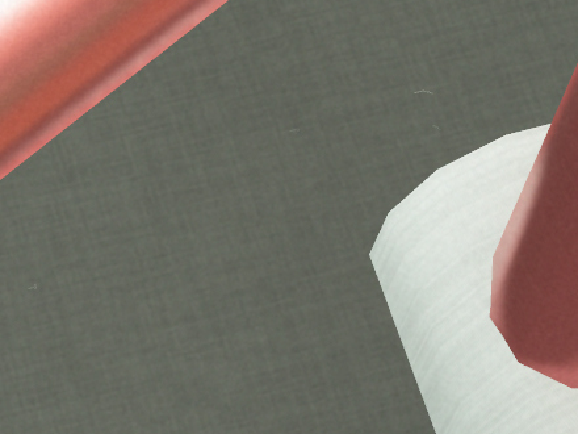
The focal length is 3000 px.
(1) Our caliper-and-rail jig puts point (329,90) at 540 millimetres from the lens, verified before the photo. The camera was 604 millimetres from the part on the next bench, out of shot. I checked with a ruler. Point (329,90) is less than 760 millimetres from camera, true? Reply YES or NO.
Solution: YES
